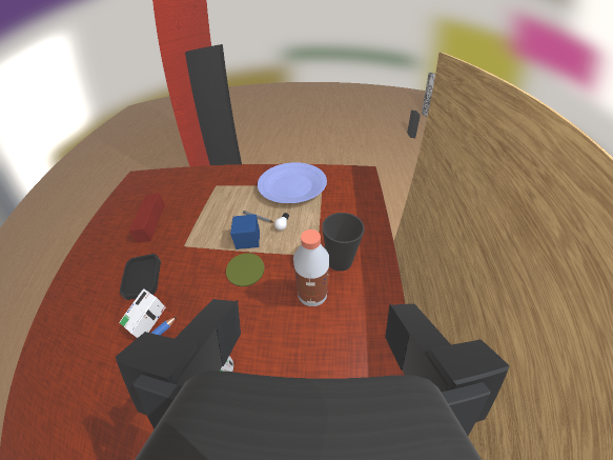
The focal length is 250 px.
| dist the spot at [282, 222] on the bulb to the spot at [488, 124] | 51.5 centimeters |
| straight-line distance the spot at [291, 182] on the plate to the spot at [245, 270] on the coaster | 33.3 centimeters |
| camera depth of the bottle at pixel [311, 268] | 40.2 centimeters |
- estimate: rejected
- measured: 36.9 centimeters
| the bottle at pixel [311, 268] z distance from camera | 36.9 centimeters |
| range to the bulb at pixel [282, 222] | 56.9 centimeters |
